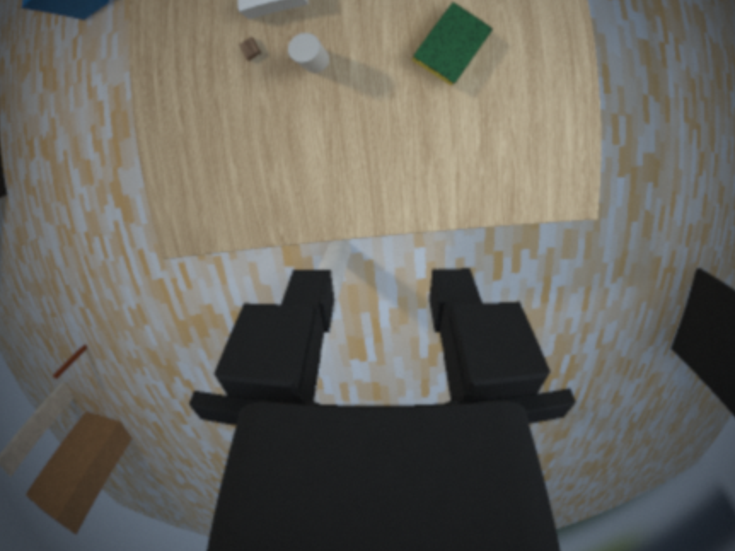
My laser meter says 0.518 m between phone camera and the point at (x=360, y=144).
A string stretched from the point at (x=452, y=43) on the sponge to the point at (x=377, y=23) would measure 0.132 m.
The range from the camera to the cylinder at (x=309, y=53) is 0.38 m.
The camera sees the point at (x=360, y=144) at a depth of 0.518 m.
